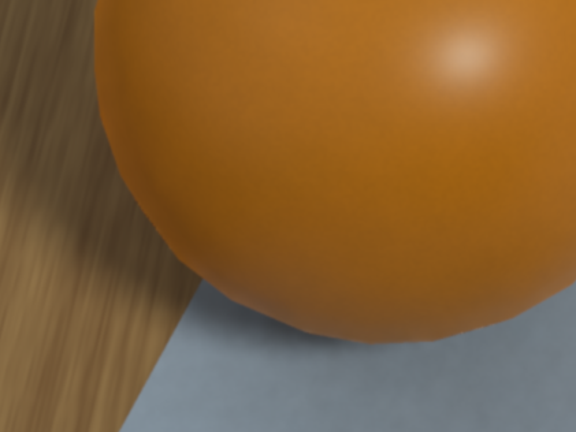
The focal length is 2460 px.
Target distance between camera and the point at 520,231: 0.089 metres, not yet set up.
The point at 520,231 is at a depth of 0.317 metres.
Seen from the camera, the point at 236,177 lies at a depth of 0.315 metres.
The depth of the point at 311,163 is 0.31 metres.
